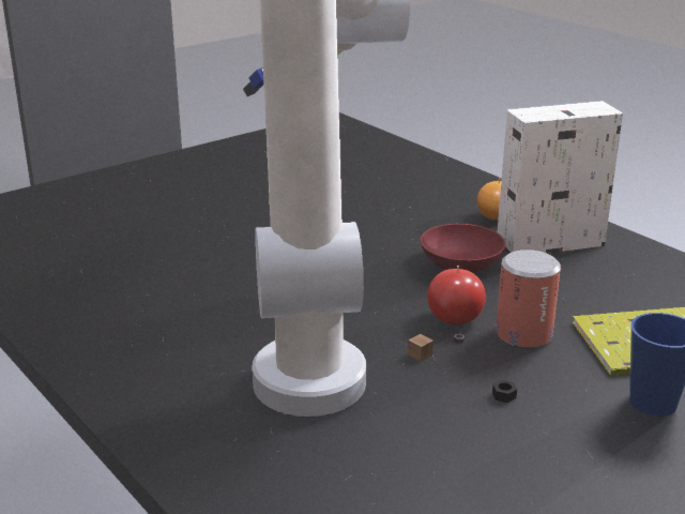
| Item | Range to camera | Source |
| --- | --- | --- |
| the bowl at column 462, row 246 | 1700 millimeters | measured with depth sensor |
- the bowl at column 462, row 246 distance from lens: 1700 millimeters.
